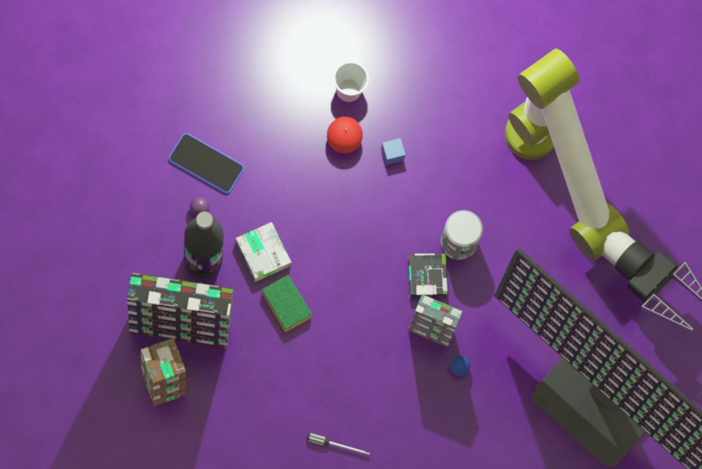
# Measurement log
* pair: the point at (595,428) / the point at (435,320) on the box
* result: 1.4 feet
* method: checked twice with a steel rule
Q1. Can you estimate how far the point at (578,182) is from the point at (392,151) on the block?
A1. 1.4 feet.

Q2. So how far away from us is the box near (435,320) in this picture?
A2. 18 feet.

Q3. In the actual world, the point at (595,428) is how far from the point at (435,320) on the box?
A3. 1.4 feet.

